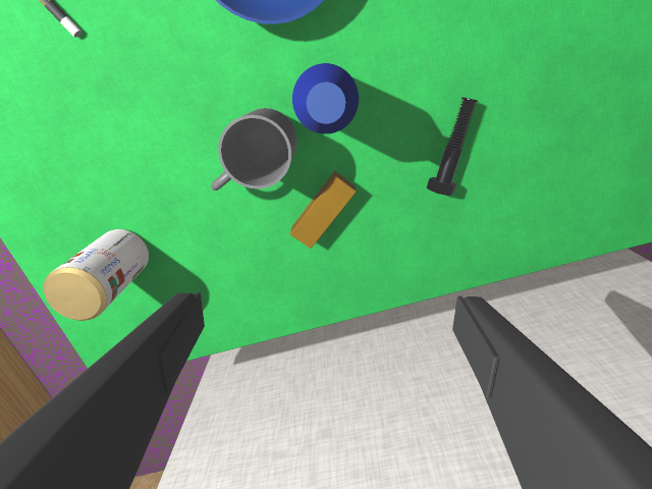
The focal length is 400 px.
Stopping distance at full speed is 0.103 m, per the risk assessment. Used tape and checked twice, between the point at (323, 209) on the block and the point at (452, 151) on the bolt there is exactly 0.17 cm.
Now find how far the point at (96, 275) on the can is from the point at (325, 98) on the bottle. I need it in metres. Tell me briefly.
approx 0.31 m
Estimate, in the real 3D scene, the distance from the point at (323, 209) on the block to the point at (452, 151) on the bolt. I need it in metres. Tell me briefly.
It looks closer to 0.167 m, so I'd double-check that 0.17 cm.
